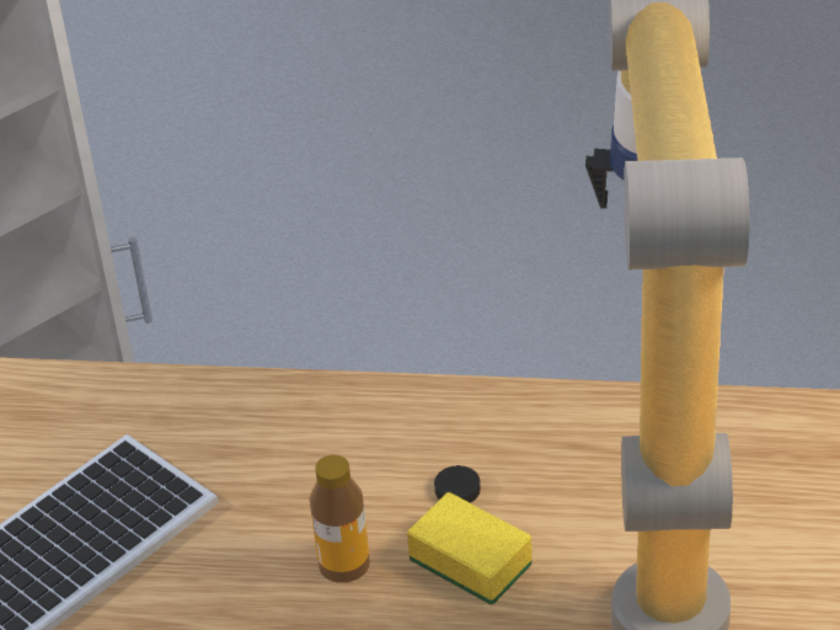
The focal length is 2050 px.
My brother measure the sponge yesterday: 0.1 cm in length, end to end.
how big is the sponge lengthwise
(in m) 0.1 cm can't be right. It looks like about 0.1 metres.
